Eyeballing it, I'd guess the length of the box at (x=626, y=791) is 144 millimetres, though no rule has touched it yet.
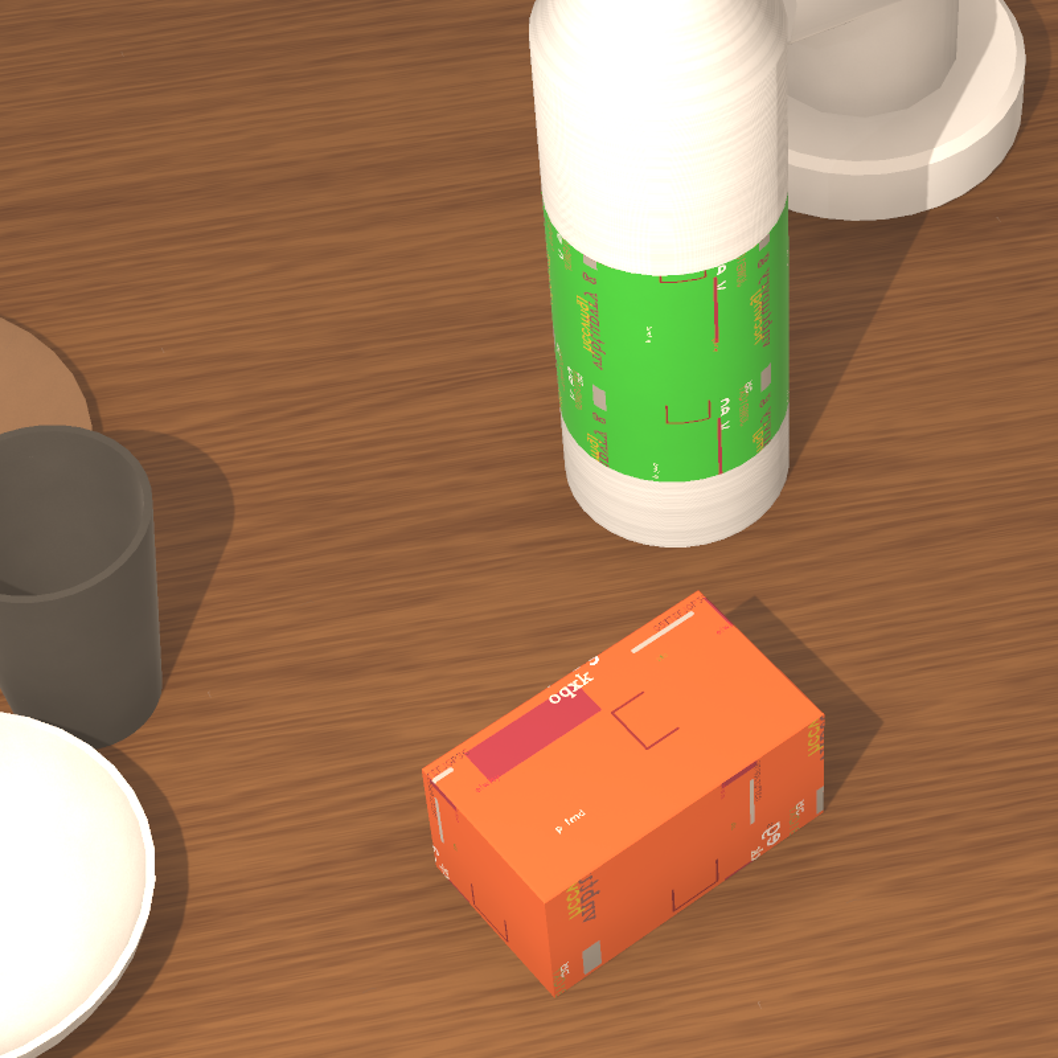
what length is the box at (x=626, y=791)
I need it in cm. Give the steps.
Depth ~ 122.2 cm
Opposite edges: (465, 899), (786, 677)
Apparent span = sqrt((786 - 465)**2 + (899 - 677)**2) = 390 px
Focal length ~ 3480 px
Physical span = depth * apparent span / focal length = 122.2 * 390 / 3480 = 13.7 cm
